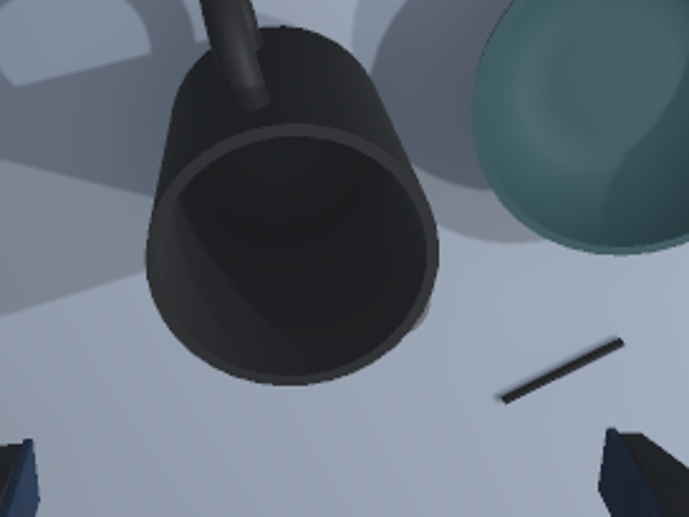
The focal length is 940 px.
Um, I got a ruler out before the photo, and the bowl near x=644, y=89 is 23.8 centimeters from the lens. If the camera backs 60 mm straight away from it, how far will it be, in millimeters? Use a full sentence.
Going by the figure you gave, it's 298 mm.
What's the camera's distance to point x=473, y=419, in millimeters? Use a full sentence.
Point x=473, y=419 has a depth from the camera of 284 mm.
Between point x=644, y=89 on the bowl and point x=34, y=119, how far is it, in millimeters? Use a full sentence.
In the real scene, point x=644, y=89 on the bowl and point x=34, y=119 are separated by 153 mm, point to point.
